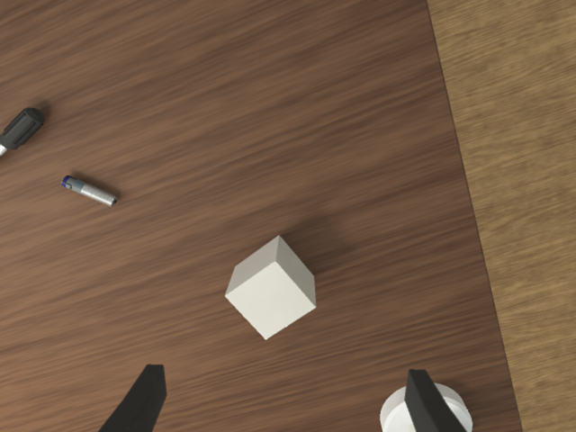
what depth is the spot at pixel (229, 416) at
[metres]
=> About 0.416 meters from the camera.
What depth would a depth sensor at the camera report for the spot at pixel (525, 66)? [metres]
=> The spot at pixel (525, 66) sits about 1.129 meters away.
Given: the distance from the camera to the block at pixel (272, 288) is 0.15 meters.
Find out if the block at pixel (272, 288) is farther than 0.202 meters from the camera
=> No.
